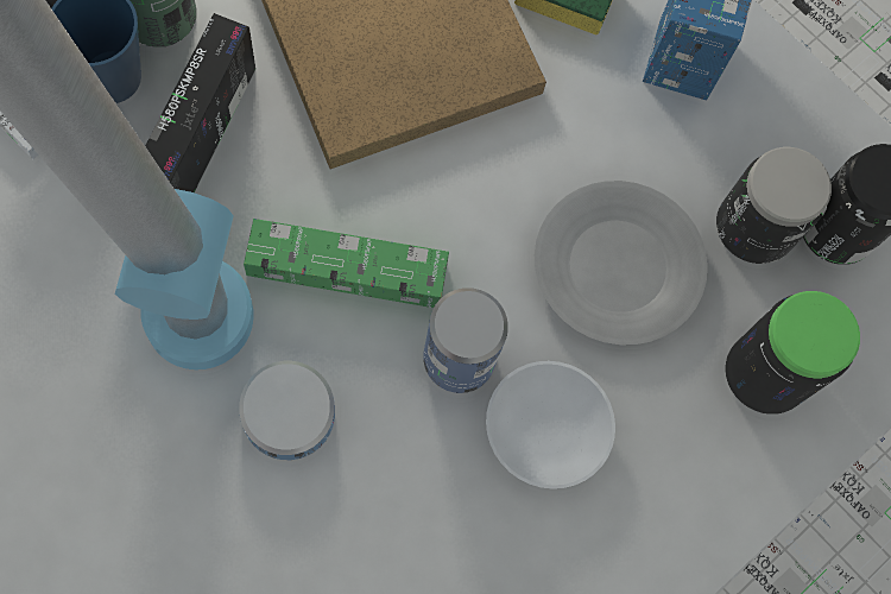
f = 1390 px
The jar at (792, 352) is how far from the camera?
It's about 1.129 meters away.
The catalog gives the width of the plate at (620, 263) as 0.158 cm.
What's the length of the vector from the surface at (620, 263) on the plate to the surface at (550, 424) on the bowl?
About 0.169 meters apart.
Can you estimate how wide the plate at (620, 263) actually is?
Roughly 0.158 meters. The 0.158 cm figure must have the wrong number or unit.
